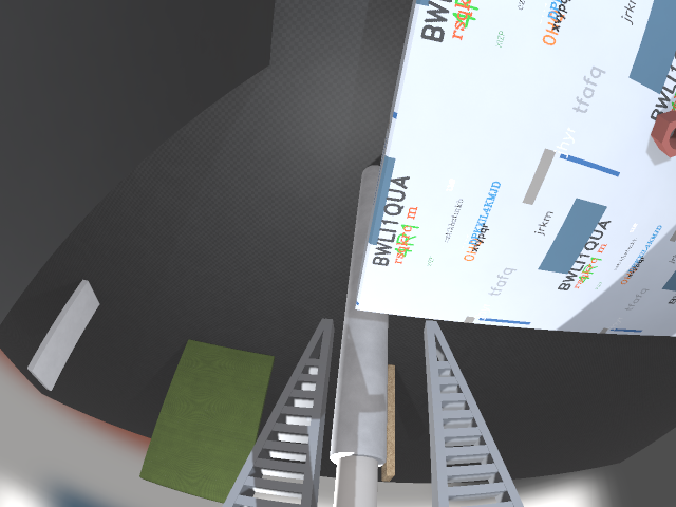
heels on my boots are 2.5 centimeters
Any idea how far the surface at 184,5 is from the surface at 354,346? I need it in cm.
About 65.4 centimeters

